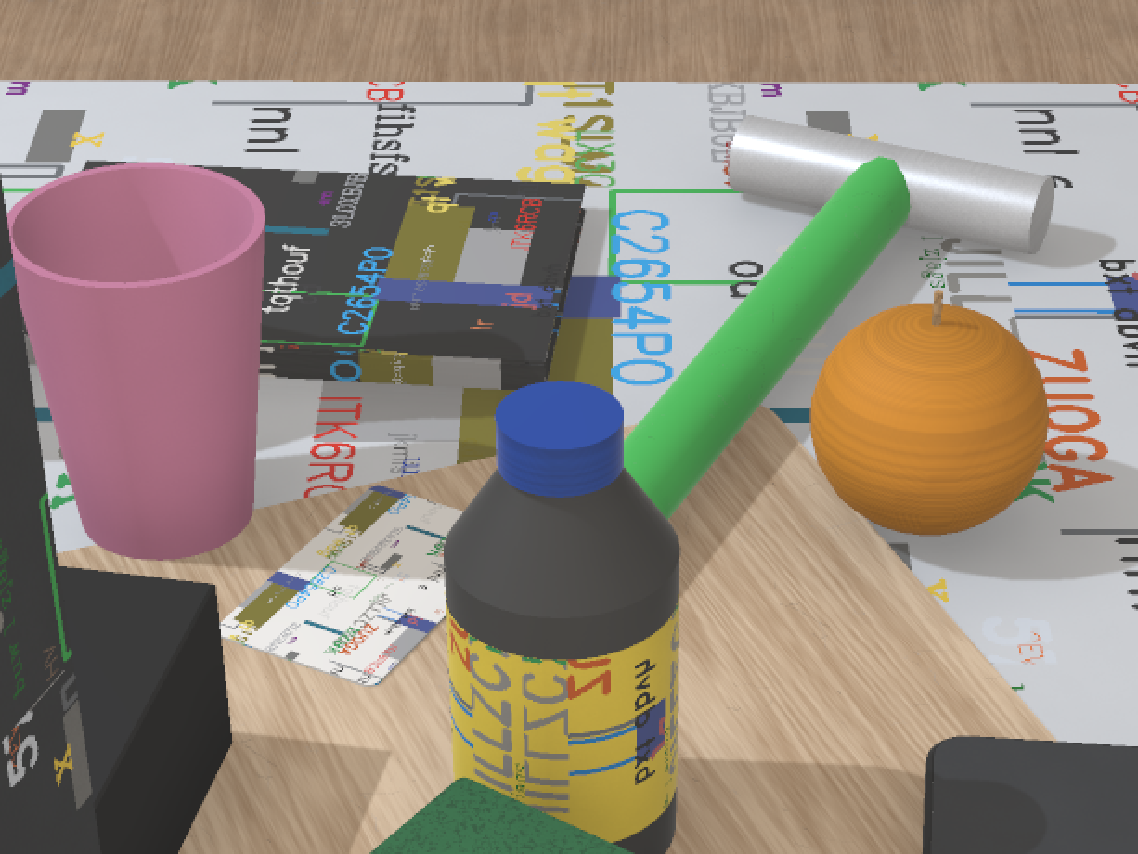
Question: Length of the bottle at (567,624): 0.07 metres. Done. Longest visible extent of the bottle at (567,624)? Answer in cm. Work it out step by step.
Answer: Physical size = 7.0 cm (your figure)
Answer: 7.0 cm
